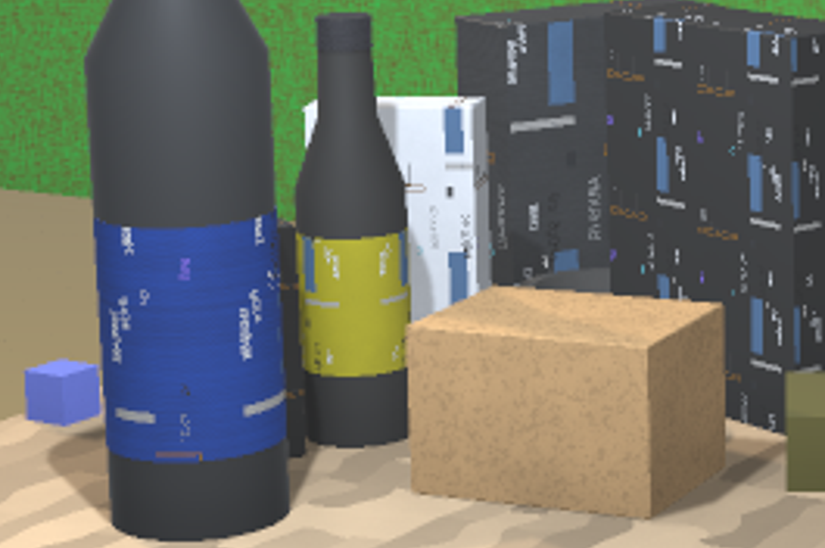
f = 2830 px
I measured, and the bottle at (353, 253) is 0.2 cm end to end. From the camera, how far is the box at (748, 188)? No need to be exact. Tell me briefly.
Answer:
1.5 meters.
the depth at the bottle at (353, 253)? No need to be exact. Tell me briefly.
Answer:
Maybe 1.5 meters.
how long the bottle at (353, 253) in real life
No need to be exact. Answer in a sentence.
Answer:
I think there's been a mix-up: it looks like 0.2 meters, not 0.2 cm.
